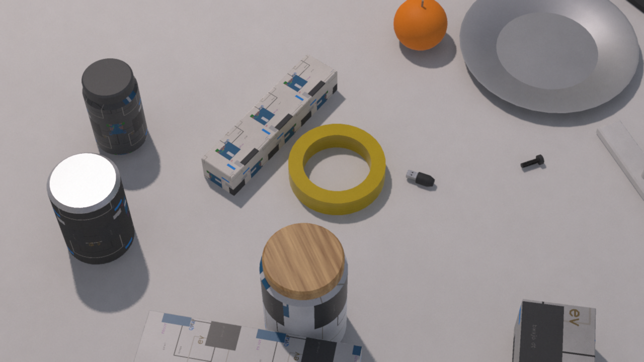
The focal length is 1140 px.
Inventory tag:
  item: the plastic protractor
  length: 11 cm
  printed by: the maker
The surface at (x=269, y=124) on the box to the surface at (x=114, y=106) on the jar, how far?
17 cm
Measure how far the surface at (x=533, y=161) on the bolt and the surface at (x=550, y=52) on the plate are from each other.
17 cm
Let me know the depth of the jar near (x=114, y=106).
122 cm
